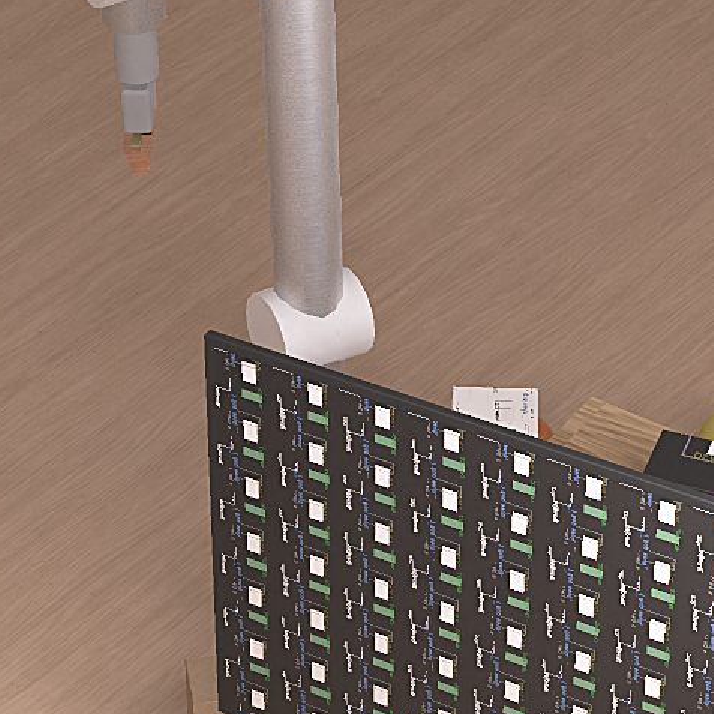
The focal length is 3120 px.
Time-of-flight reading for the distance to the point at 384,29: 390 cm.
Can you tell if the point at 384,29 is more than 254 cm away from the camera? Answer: yep
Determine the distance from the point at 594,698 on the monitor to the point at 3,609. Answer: 77 cm
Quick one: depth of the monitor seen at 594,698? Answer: 250 cm
